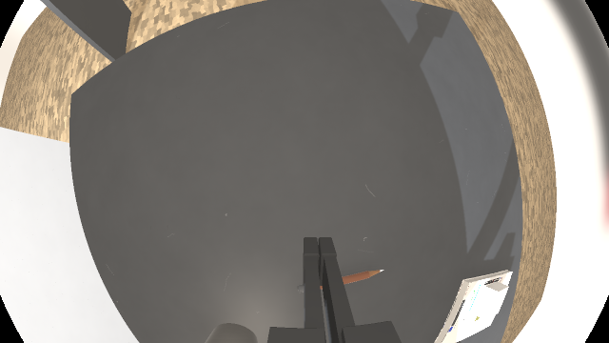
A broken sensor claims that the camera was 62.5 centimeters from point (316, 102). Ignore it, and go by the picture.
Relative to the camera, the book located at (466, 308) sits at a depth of 21.4 centimeters.
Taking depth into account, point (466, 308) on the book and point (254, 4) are 57 centimeters apart.
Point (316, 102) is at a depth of 20.6 centimeters.
